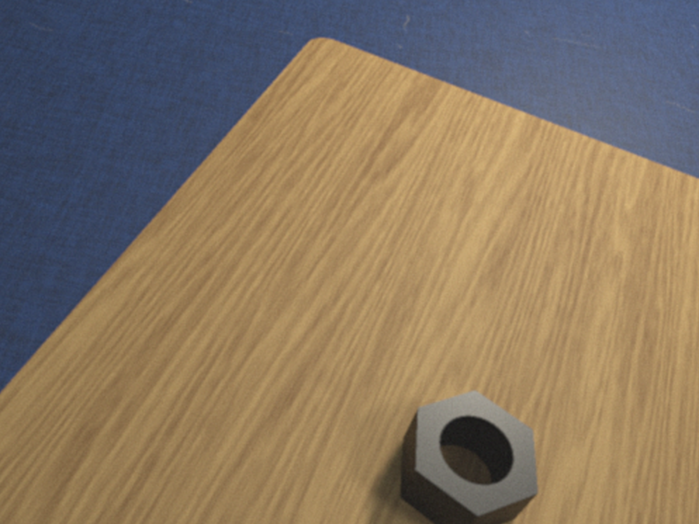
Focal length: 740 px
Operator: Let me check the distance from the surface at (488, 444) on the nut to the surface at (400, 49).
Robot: 251 mm
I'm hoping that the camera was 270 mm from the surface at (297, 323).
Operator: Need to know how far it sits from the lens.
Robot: 280 mm
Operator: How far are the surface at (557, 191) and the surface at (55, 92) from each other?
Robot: 241 mm
